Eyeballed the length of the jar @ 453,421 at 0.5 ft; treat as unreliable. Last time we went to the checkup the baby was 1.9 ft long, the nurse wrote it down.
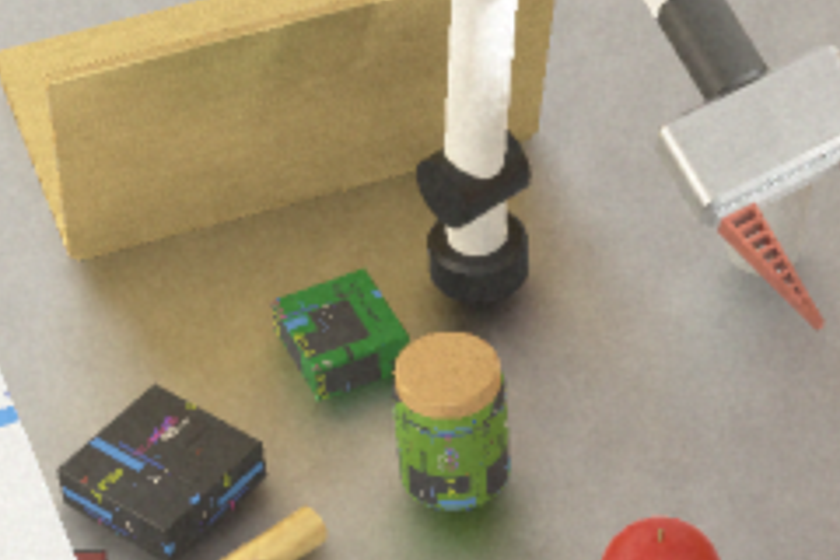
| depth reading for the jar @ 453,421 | 6.2 ft. |
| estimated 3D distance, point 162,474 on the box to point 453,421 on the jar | 0.6 ft. |
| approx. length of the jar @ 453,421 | 0.4 ft. |
